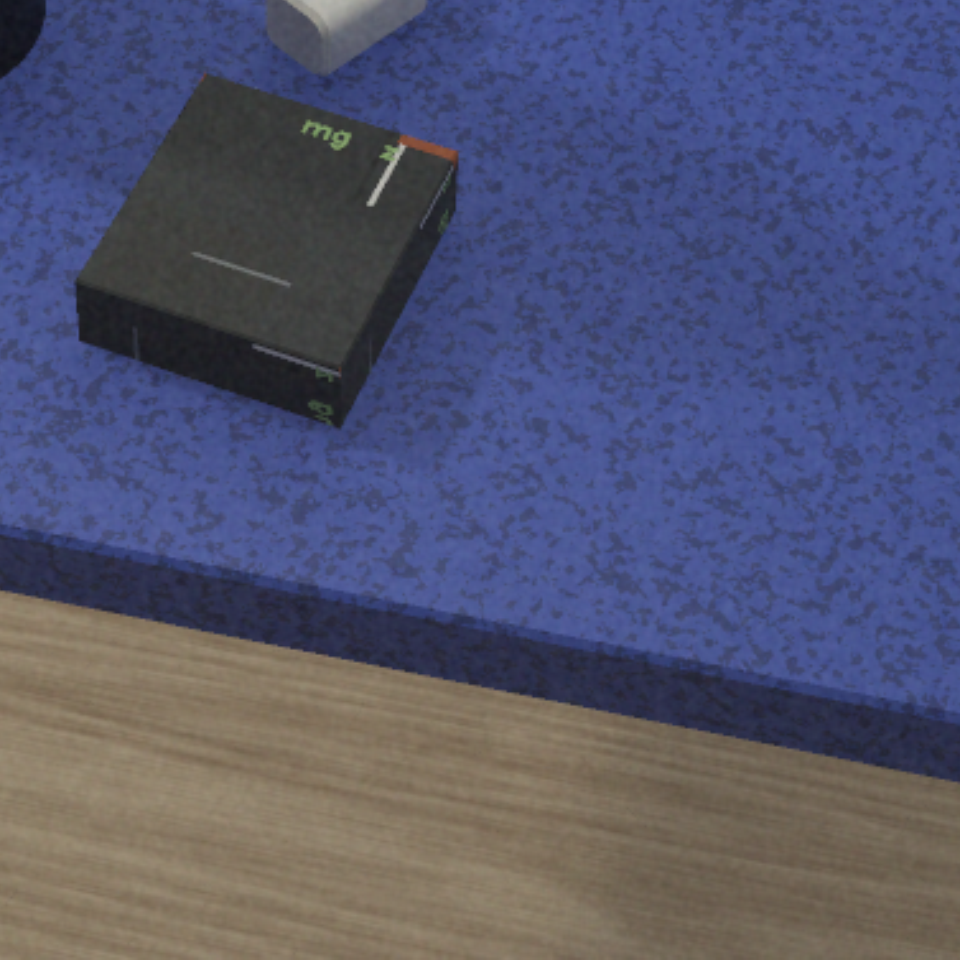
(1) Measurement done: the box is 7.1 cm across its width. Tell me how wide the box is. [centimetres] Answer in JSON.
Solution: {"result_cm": 7.1}
